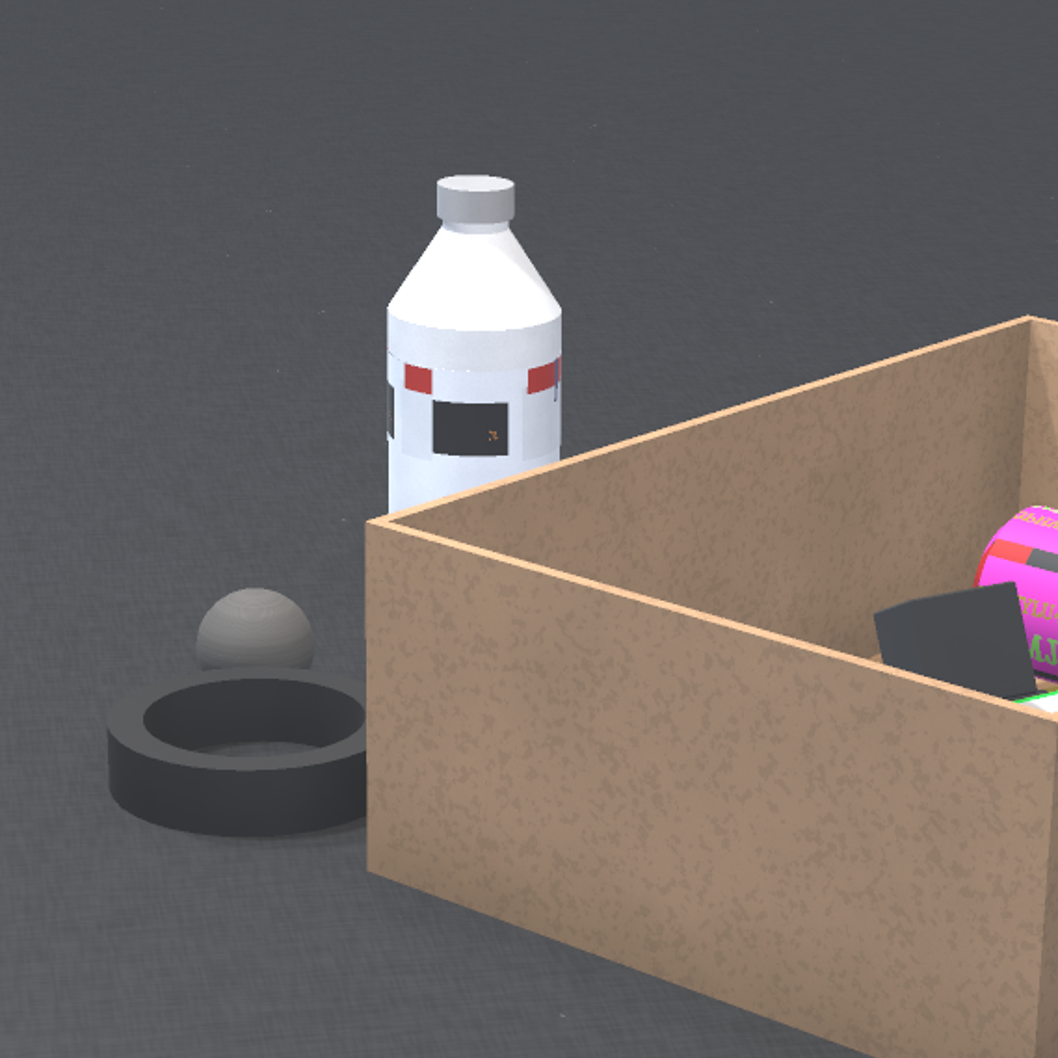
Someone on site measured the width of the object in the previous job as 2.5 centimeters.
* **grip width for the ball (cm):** 4
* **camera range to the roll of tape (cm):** 112
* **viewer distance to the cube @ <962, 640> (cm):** 114
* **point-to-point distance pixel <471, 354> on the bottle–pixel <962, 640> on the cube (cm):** 27
